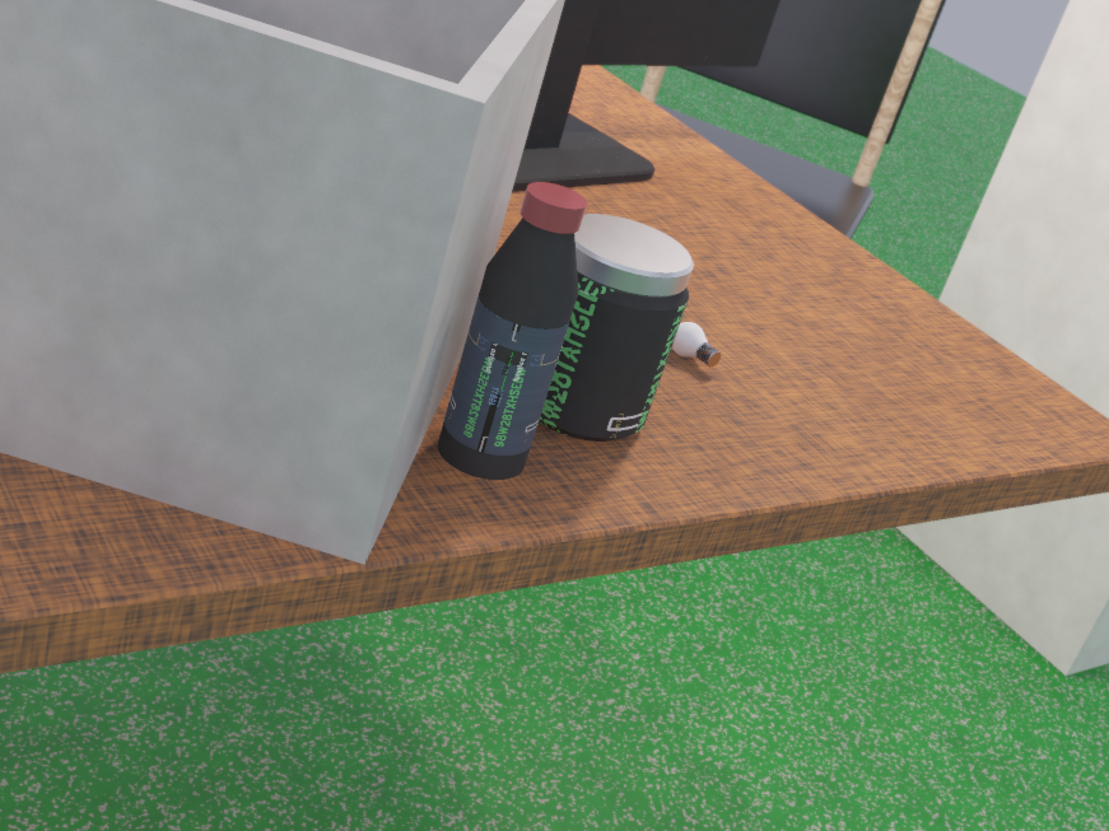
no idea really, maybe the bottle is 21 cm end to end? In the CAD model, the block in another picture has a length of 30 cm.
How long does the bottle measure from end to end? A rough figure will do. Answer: 15 cm.
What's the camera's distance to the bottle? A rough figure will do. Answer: 69 cm.
